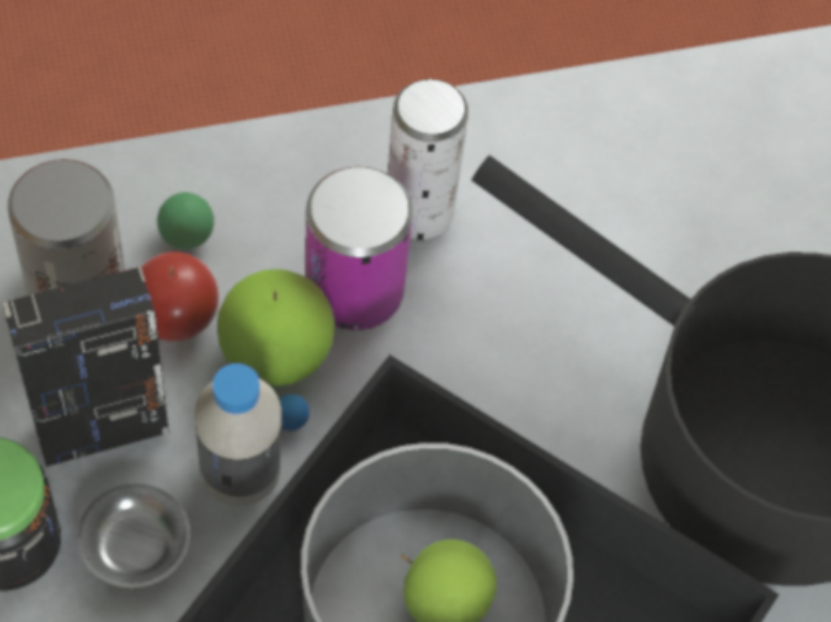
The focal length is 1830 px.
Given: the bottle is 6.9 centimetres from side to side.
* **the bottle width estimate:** 6.9 centimetres.
